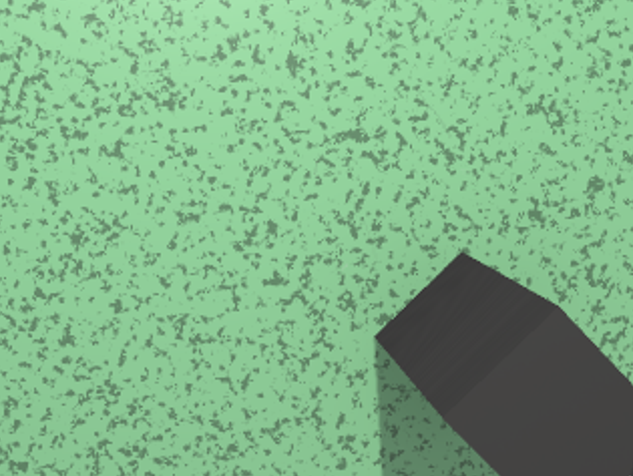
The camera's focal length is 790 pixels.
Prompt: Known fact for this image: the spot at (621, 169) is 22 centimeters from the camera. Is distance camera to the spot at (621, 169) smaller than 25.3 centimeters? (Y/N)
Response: Y

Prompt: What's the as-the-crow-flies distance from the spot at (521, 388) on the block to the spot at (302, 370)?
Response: approximately 6.4 centimeters

